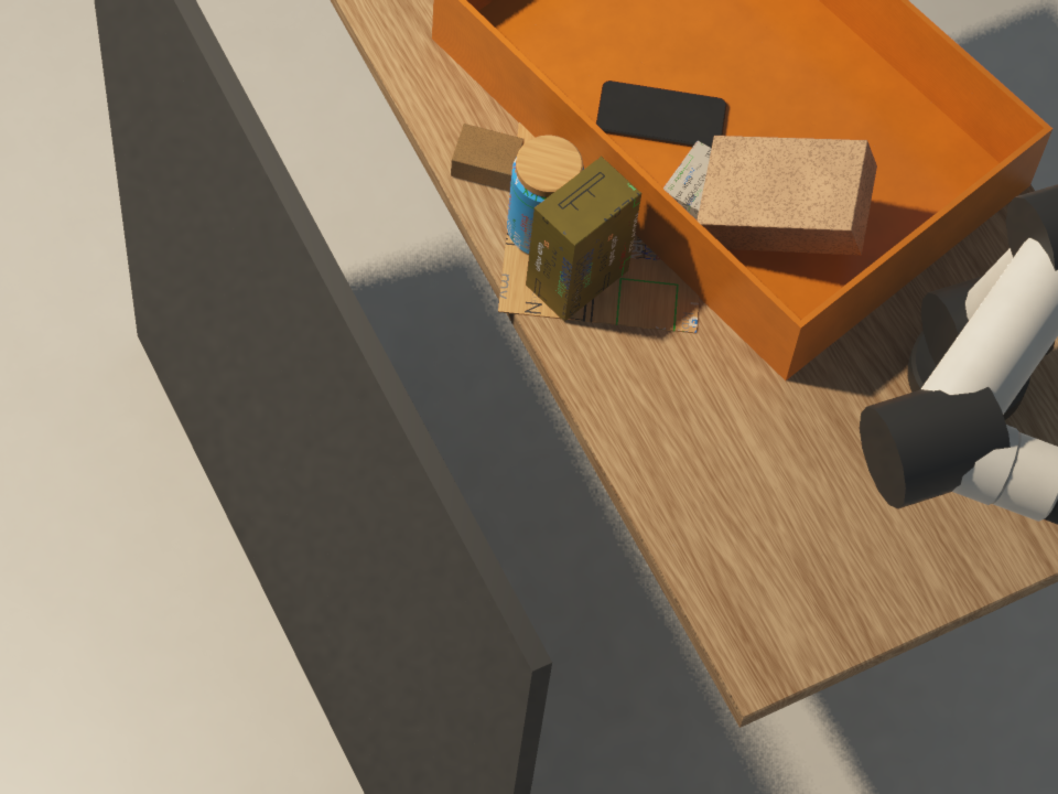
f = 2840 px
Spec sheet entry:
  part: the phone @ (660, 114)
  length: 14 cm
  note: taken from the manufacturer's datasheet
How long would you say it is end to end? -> Using the given value, 14 cm.
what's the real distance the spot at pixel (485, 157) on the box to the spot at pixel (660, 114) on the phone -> It comes to 22 cm.
